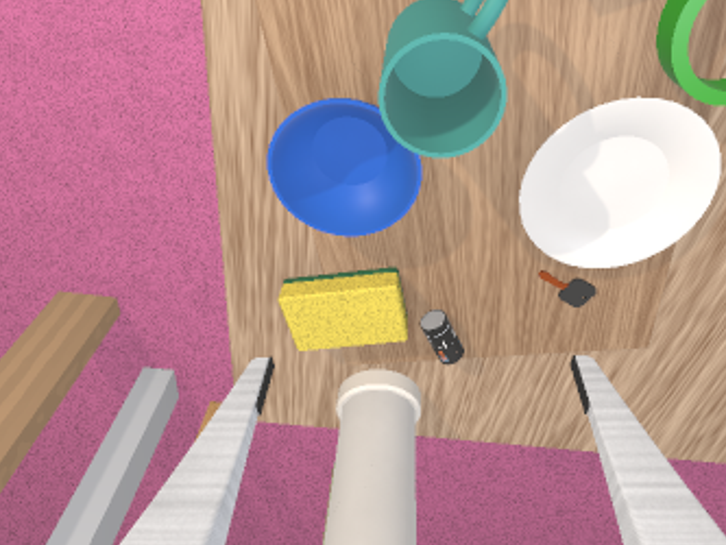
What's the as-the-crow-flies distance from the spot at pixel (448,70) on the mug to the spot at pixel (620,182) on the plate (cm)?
About 16.1 cm.

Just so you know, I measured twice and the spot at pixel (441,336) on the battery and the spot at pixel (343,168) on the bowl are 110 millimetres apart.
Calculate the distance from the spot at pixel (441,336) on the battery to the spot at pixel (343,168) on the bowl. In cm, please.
It comes to 11 cm.

